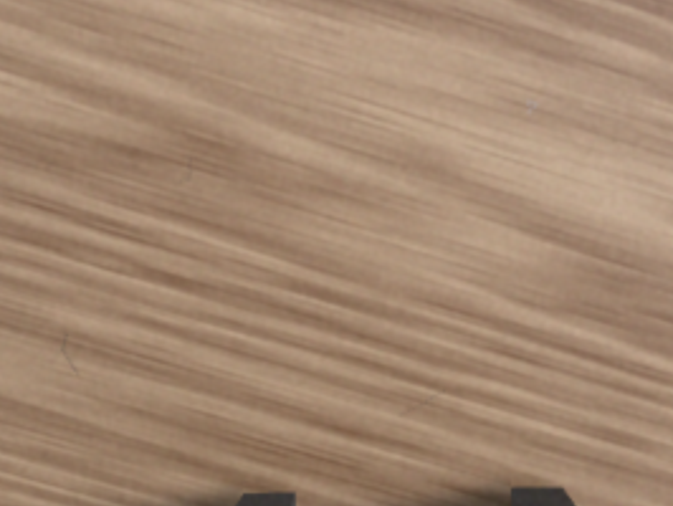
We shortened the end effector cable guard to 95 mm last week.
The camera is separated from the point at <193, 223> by 144 mm.
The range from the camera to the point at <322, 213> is 143 mm.
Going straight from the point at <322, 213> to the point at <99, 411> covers 42 mm.
